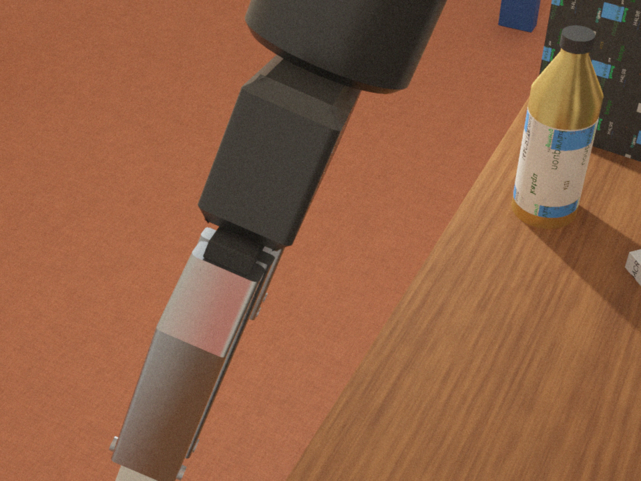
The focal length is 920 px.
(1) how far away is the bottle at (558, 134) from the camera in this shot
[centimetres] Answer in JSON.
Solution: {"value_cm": 87.8}
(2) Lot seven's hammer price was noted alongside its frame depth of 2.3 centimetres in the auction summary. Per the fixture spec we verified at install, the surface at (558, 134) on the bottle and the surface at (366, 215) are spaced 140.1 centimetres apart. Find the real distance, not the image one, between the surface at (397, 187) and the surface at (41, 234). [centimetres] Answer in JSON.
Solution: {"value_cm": 89}
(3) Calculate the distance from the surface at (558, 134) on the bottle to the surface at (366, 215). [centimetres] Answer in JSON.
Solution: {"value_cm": 140.1}
